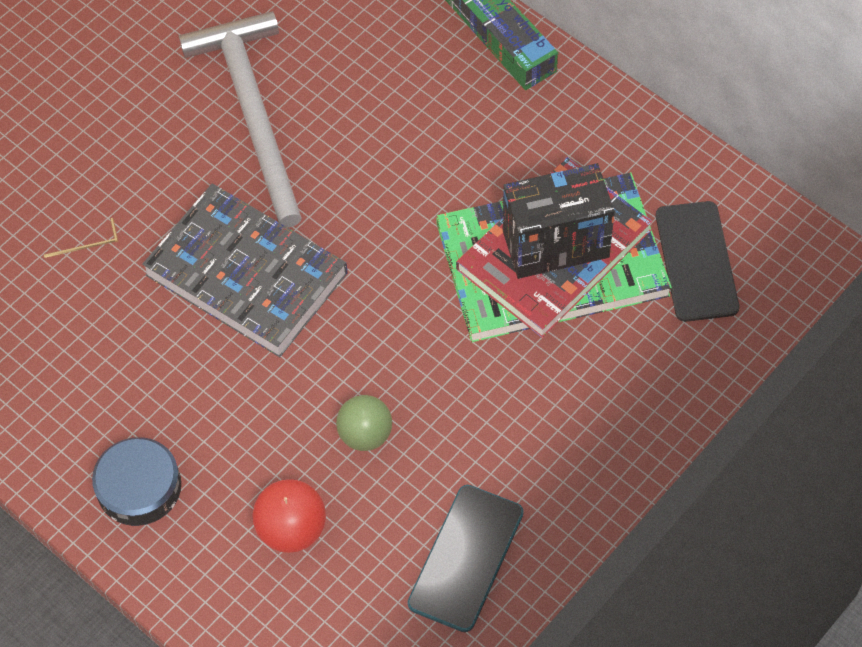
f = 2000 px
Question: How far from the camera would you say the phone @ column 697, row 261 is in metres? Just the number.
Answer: 2.14

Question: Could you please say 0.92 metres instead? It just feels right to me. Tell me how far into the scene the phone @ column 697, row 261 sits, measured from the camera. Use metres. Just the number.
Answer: 2.14

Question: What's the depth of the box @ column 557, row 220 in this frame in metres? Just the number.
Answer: 2.02

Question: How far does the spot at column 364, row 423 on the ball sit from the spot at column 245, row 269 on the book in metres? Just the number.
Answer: 0.24

